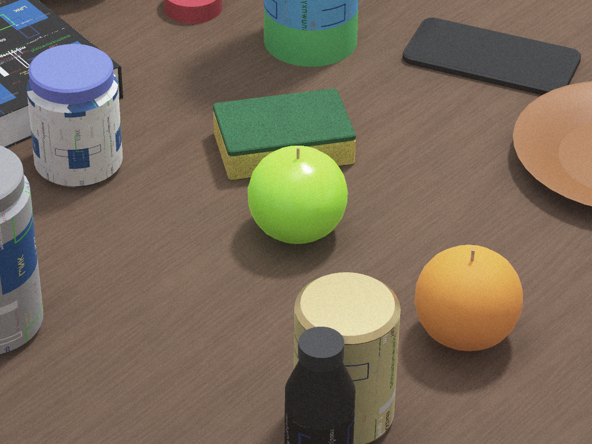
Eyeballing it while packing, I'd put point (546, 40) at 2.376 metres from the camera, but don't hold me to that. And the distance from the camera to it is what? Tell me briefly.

1.72 metres.

